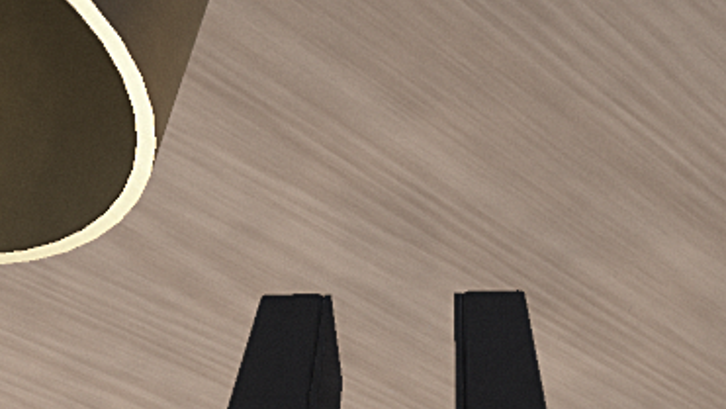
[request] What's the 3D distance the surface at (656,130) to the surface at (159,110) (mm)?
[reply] 176
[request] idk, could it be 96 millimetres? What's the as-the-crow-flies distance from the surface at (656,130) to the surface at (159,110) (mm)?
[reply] 176
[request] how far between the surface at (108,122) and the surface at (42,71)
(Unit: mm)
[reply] 32
